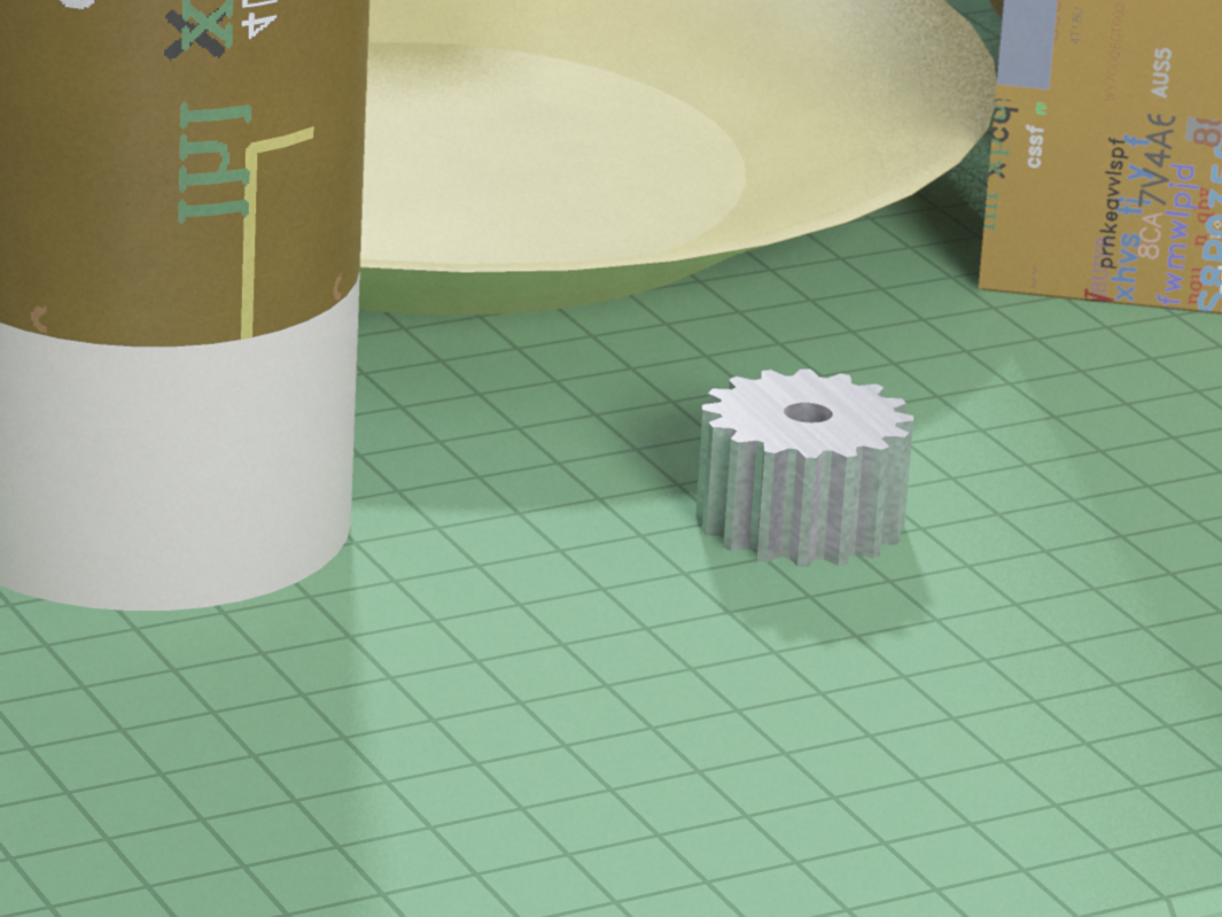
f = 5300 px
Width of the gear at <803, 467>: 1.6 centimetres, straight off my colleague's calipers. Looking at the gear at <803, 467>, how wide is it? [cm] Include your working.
True span = 1.6 cm (given)
Answer: 1.6 cm
